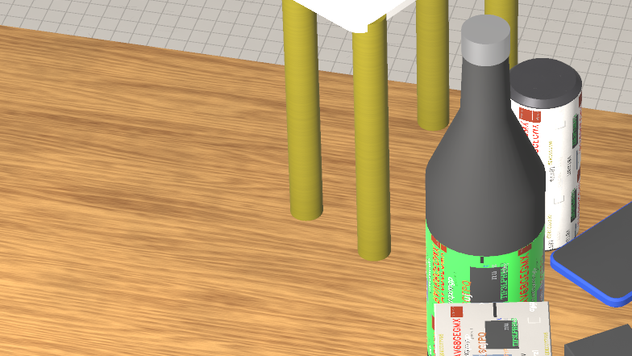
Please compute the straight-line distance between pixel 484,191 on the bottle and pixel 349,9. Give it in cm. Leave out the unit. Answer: 20
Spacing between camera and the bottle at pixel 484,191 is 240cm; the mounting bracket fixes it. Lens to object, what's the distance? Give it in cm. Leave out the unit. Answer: 240
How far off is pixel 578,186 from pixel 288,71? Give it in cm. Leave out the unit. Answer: 21
